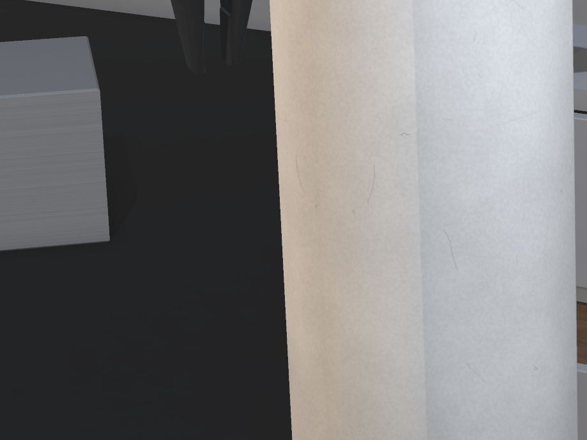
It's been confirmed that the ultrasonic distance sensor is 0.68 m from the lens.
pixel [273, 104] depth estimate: 3.814 m
